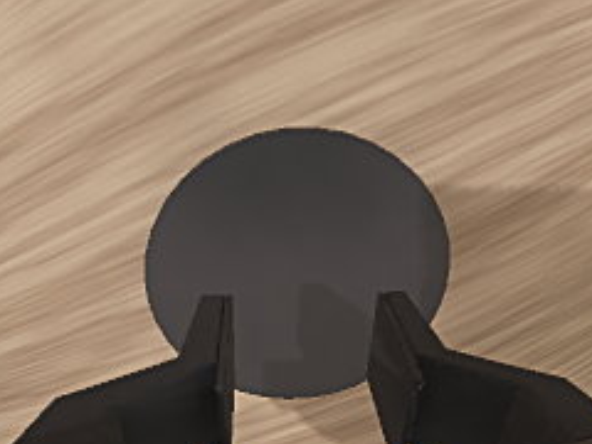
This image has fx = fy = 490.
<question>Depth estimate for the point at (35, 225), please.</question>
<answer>13.1 centimetres</answer>
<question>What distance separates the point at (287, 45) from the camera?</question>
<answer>11.8 centimetres</answer>
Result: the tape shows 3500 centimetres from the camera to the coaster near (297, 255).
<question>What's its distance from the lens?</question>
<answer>It looks closer to 13.7 centimetres, so I'd double-check that 3500 centimetres.</answer>
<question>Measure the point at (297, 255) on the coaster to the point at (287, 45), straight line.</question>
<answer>5.8 centimetres</answer>
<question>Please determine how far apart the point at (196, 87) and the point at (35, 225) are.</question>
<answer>6.5 centimetres</answer>
